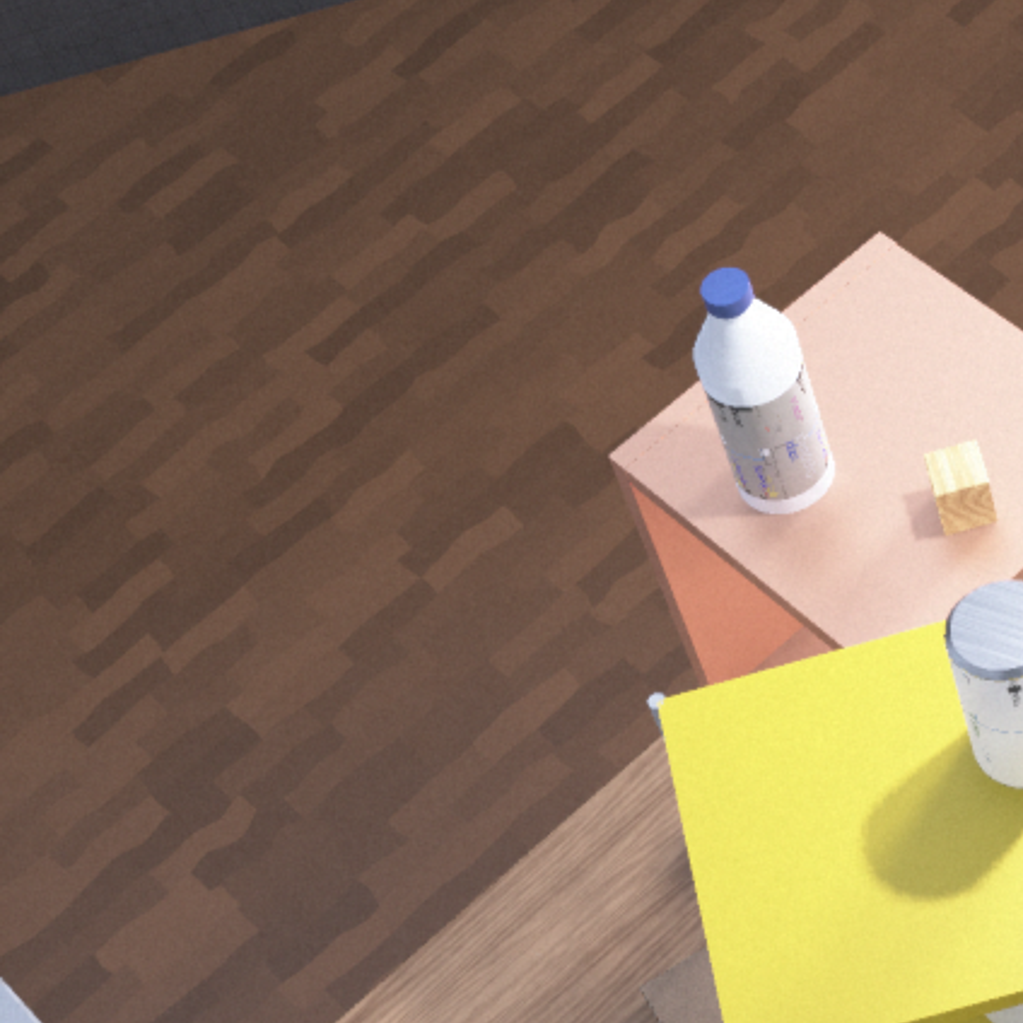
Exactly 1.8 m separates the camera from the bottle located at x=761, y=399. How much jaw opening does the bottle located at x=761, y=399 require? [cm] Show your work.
Distance from the camera = 180.0 cm (your figure)
Endpoints: (709, 406), (805, 374)
Apparent span = sqrt((805 - 709)^2 + (406 - 374)^2) = 101 px
Focal length ≈ 2870 px
Real span = distance from the camera * apparent span / focal length = 180.0 * 101 / 2870 = 6.3 cm
